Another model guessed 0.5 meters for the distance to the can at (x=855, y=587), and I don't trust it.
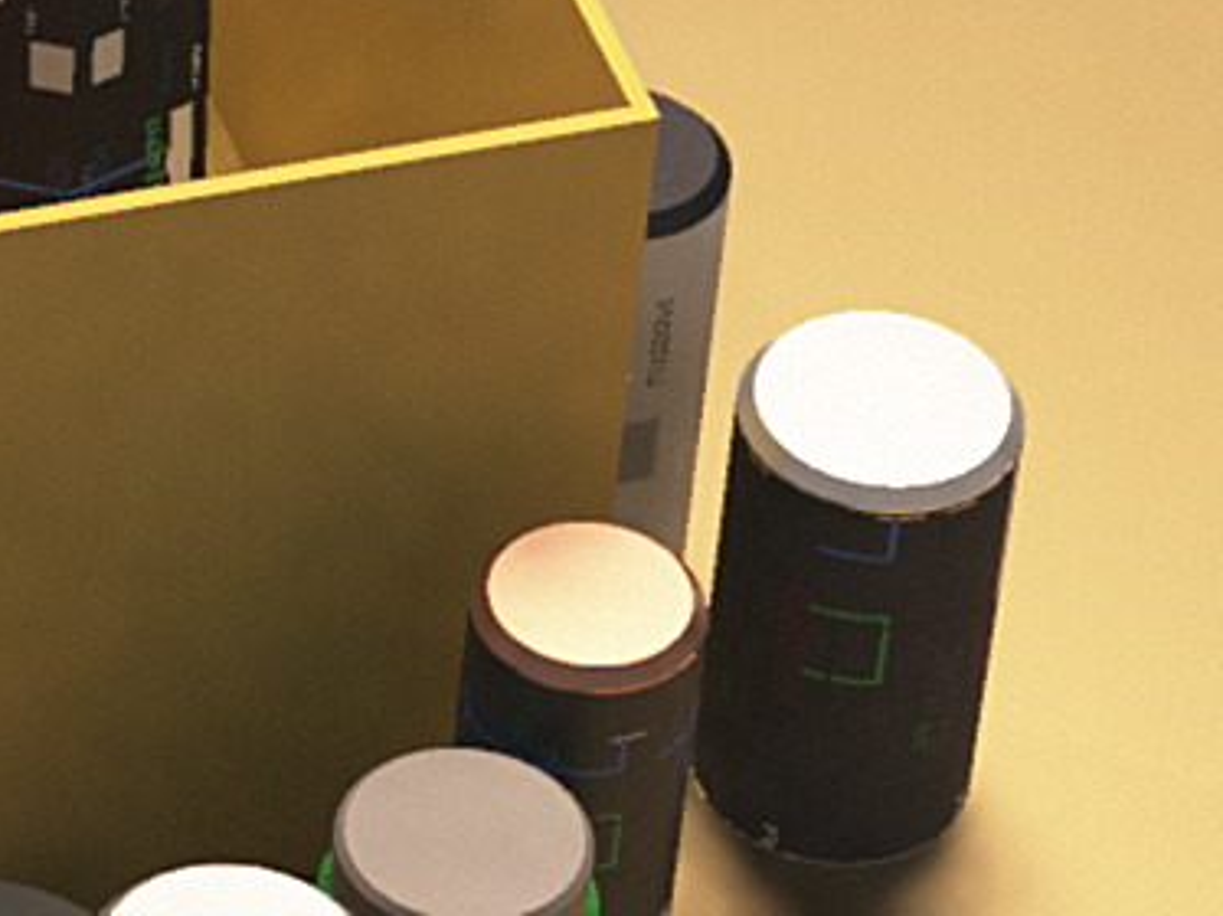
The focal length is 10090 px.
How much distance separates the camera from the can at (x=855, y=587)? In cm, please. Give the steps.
Actual span ≈ 6.5 cm
Opposite edges: (714, 568), (996, 608)
Apparent span = sqrt((996 - 714)^2 + (608 - 568)^2) = 285 px
Depth = focal length * actual span / apparent span = 10090 * 6.5 / 285 = 230.1 cm
